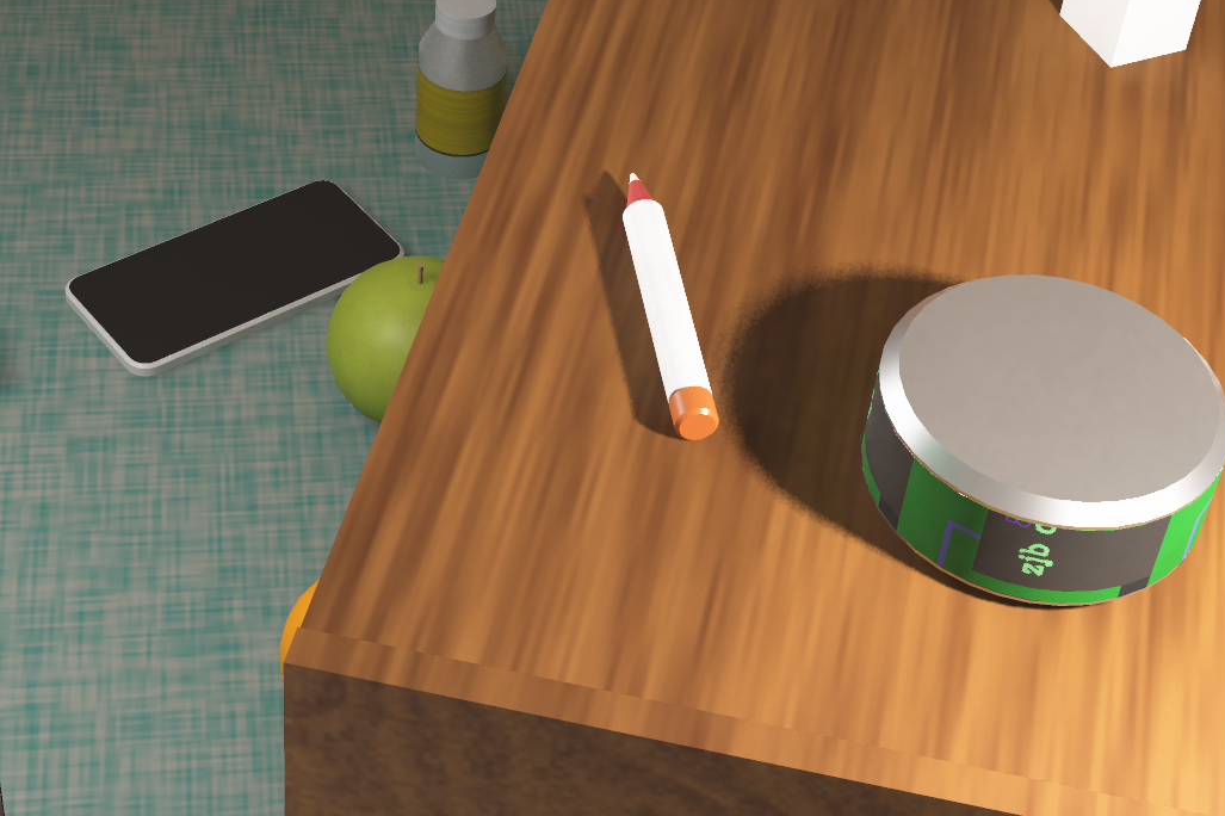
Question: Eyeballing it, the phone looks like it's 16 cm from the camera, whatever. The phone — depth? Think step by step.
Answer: True span ≈ 15.3 cm
Endpoints: (95, 334), (372, 219)
Span in the image = √((372 − 95)² + (334 − 219)²) = 300 px
Focal length ≈ 2440 px
Depth = focal length × true span ÷ span in the image = 2440 × 15.3 ÷ 300 = 124.4 cm
